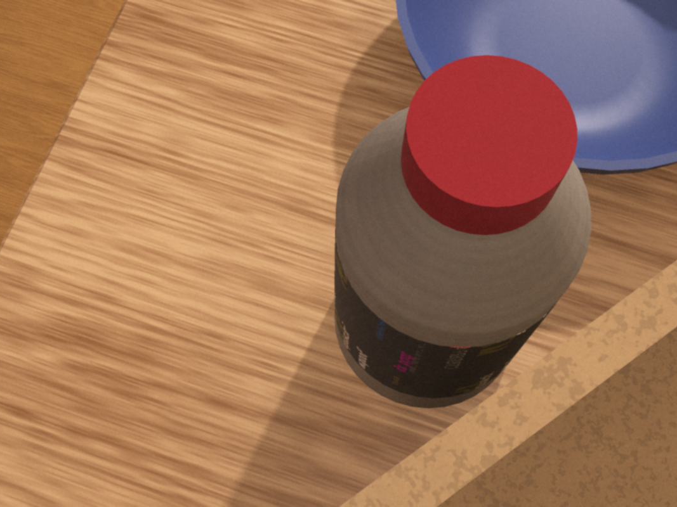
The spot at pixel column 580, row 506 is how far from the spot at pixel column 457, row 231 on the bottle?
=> 0.117 m
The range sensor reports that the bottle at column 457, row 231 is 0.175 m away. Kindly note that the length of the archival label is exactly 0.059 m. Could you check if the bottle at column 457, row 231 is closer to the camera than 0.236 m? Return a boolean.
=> true
